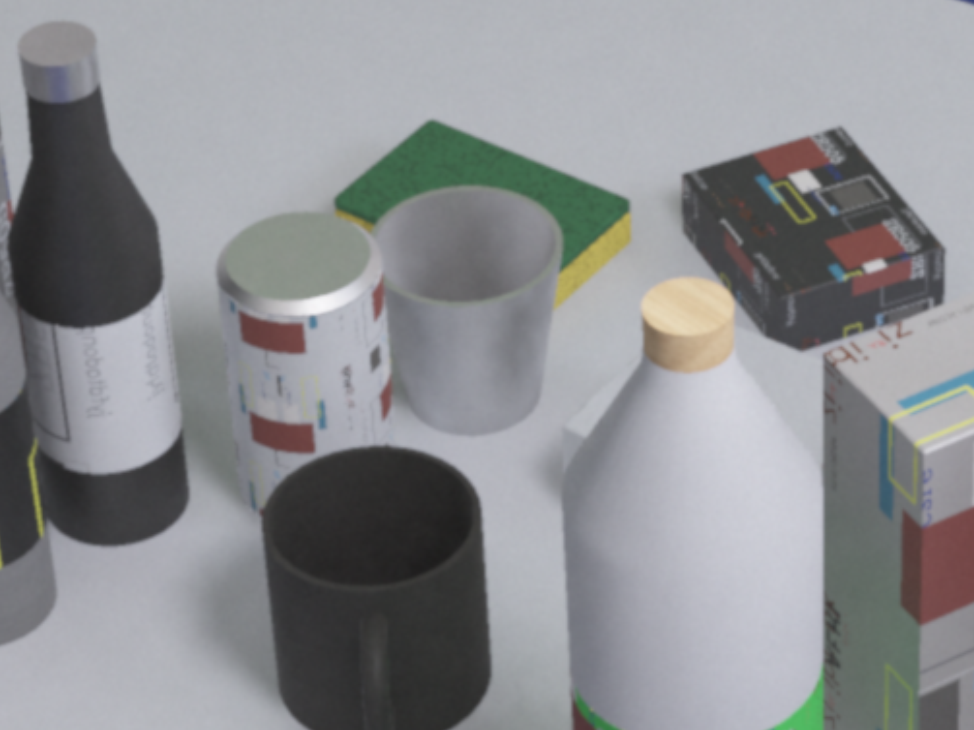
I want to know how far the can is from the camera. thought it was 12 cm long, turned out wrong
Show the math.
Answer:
Real size ≈ 9.8 cm
Edges: (293, 214), (318, 456)
Size in the image = √((318 − 293)² + (456 − 214)²) = 243 px
Focal length ≈ 4480 px
Depth = focal length × real size / size in the image = 4480 × 9.8 / 243 = 180.7 cm
